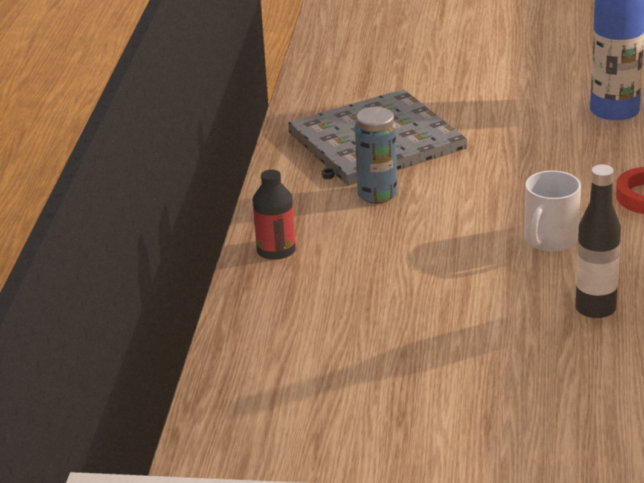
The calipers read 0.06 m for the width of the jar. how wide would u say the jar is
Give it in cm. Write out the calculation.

Actual size ≈ 6.0 cm, as given
No estimate is needed, so the answer is 6.0 cm.
